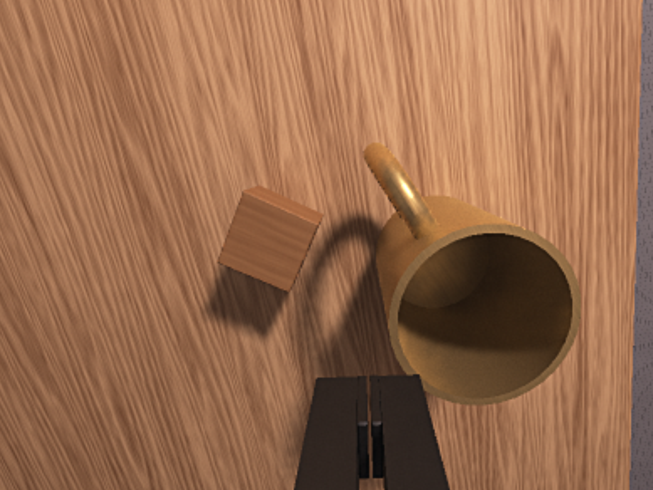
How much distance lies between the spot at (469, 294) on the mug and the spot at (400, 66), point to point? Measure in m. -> About 0.126 metres
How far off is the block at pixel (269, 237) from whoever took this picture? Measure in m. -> About 0.215 metres
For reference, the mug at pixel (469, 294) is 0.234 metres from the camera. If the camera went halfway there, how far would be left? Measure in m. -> 0.117 metres
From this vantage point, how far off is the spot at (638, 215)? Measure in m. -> About 0.974 metres
